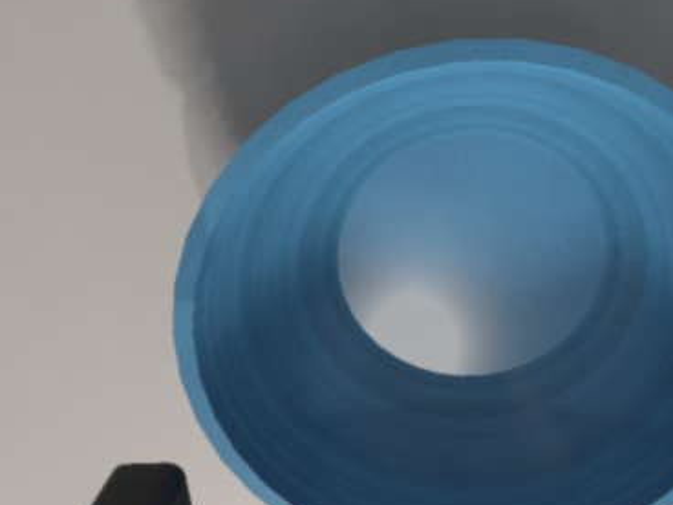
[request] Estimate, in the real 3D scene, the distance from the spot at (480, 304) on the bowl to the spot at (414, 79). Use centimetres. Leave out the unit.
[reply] 5.2
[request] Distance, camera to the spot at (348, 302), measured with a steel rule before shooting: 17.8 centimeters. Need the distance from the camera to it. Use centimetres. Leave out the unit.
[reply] 17.8
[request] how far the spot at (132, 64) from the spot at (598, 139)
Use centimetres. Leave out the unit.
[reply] 7.9
